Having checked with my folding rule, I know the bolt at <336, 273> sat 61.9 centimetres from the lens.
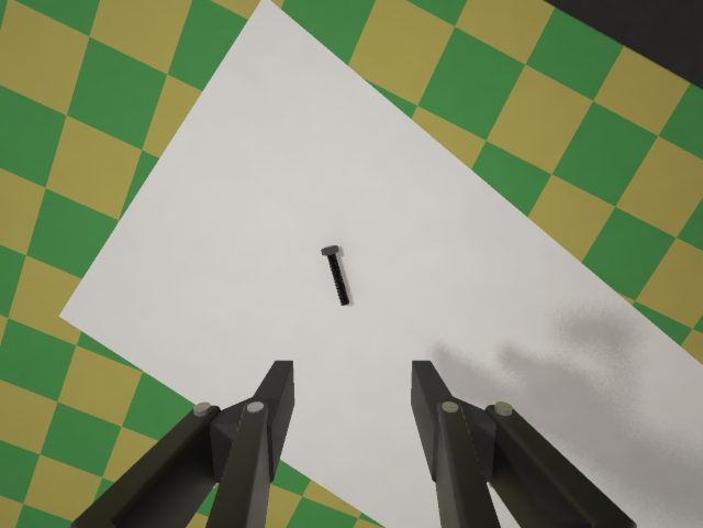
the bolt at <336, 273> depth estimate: 61.9 centimetres
